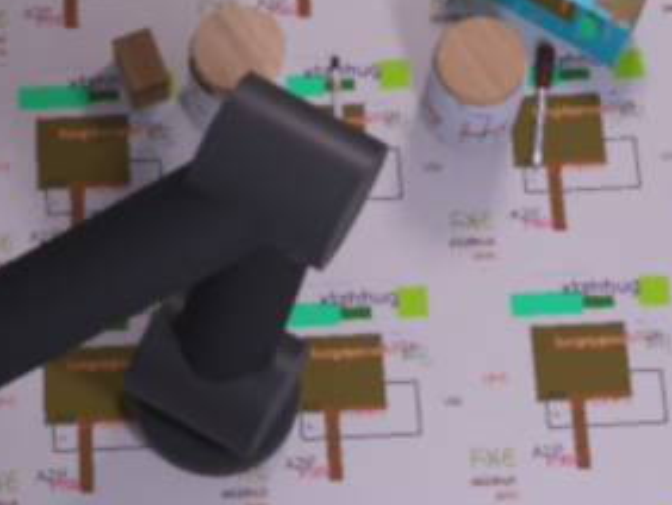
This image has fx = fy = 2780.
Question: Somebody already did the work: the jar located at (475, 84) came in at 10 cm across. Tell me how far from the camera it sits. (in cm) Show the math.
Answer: Physical size ≈ 10.0 cm (your figure)
Opposite edges: (429, 70), (520, 98)
Apparent size = sqrt((520 - 429)^2 + (98 - 70)^2) = 95 px
Depth = focal length * physical size / apparent size = 2780 * 10.0 / 95 = 292.6 cm
